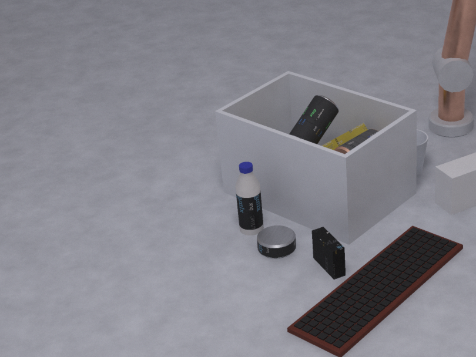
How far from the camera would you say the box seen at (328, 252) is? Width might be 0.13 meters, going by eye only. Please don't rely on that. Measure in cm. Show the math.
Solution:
True size ≈ 10.4 cm
Opposite edges: (312, 235), (345, 270)
Size in pixels = √((345 − 312)² + (270 − 235)²) = 48 px
Focal length ≈ 1010 px
Distance from the camera = focal length × true size / size in pixels = 1010 × 10.4 / 48 = 218.8 cm
